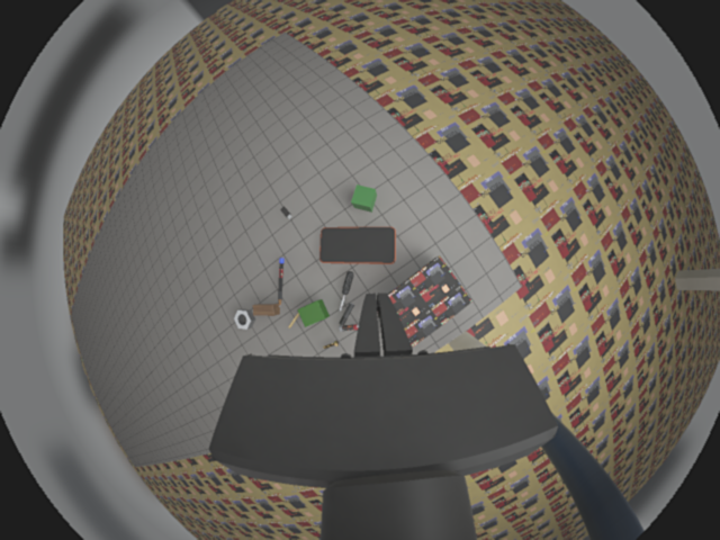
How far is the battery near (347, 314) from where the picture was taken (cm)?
43
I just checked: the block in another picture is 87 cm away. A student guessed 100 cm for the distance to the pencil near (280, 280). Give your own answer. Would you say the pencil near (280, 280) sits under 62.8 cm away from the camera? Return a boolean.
true
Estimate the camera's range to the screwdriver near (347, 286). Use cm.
42.9
